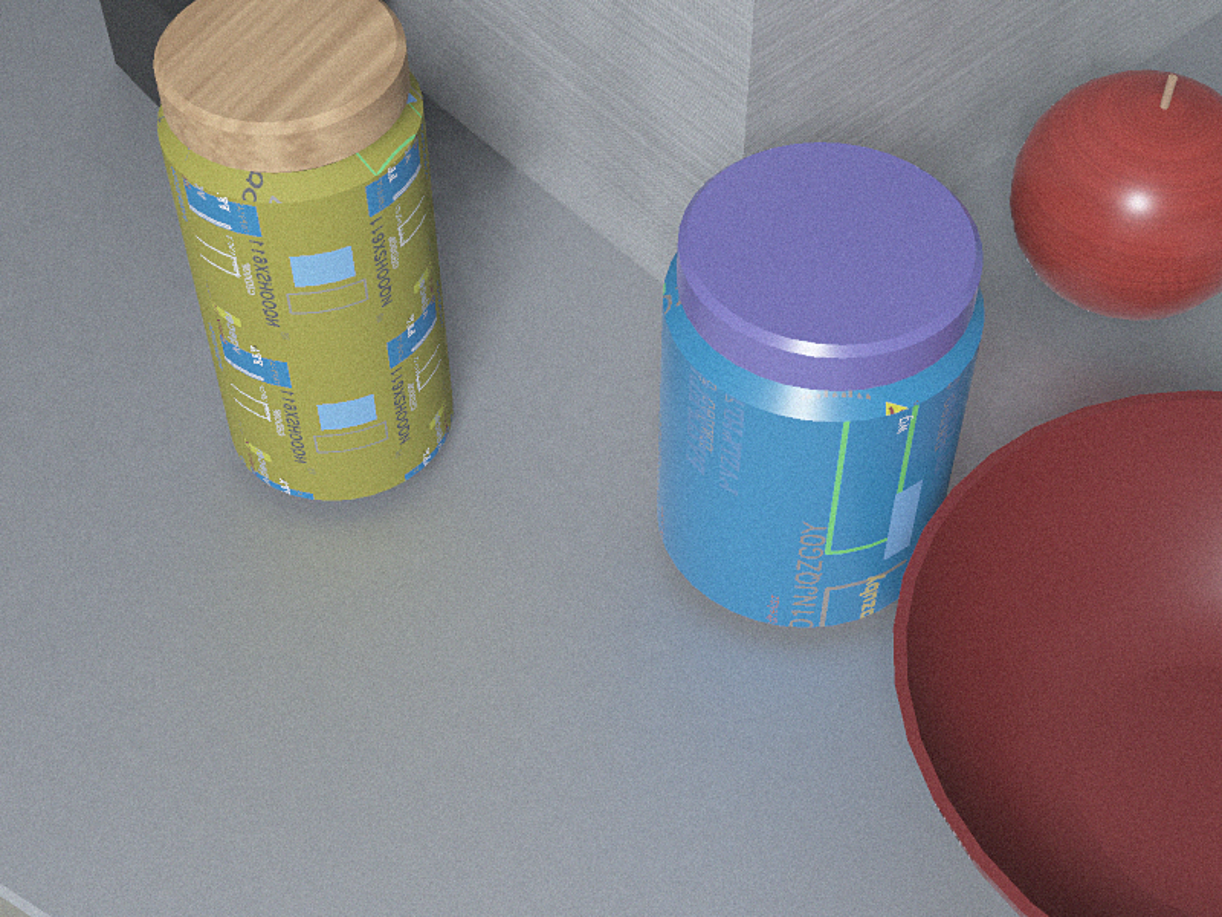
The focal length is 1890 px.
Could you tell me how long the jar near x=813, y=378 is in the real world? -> 12.3cm
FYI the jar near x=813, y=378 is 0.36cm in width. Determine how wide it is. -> About 7.3cm, going by the photo. Is 0.36cm a typo?
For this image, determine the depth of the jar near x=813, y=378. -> 42cm
